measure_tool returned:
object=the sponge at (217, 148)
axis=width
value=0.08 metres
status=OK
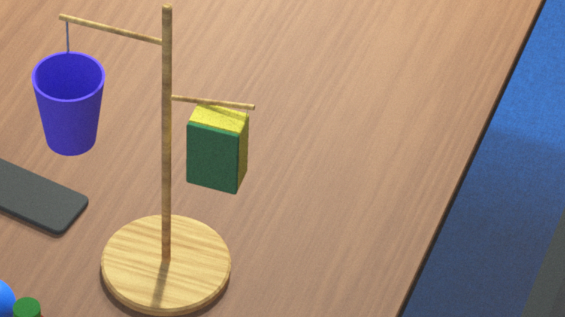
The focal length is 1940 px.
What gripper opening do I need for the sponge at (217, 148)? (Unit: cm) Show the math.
Actual span ≈ 8.0 cm (from the question)
There's nothing to calculate: the width is 8.0 cm.
